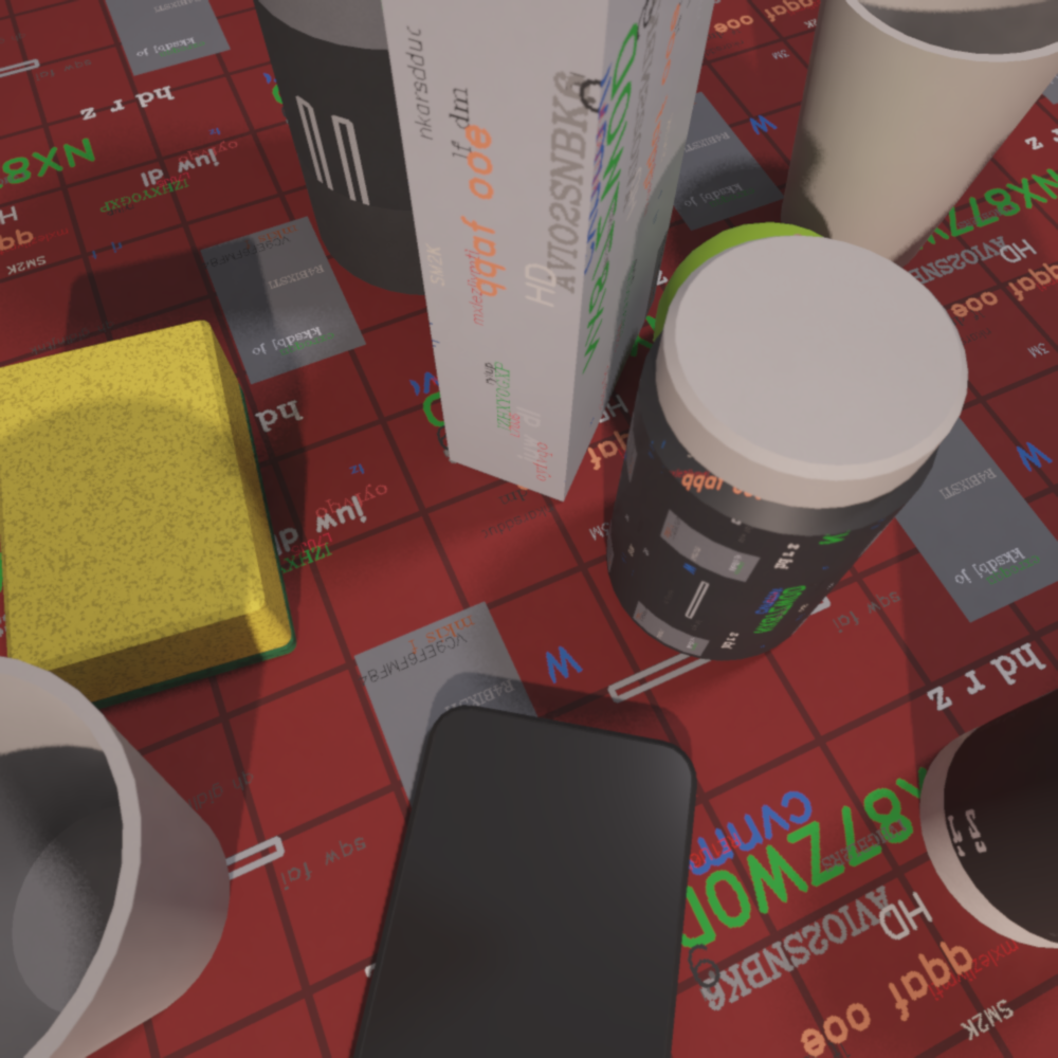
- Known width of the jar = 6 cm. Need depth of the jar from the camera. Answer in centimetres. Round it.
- The depth is 16 cm.
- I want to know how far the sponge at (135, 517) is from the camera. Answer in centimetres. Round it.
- 23 cm from the camera.
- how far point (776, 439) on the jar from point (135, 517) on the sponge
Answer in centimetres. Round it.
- 17 cm
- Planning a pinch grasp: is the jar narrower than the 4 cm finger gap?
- No.
